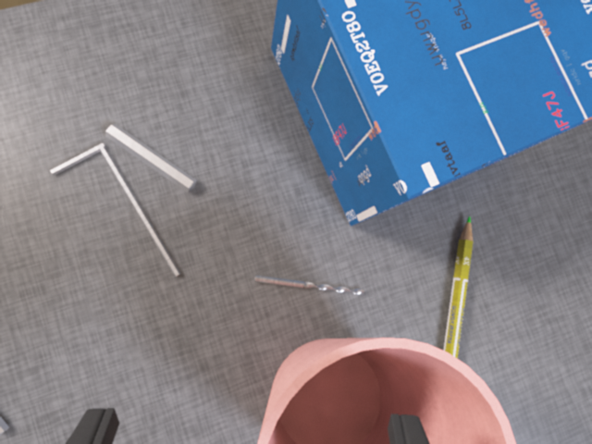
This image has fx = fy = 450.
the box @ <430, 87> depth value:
16.4 cm.
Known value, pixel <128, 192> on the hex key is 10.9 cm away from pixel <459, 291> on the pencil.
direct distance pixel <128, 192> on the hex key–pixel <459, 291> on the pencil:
10.9 cm.
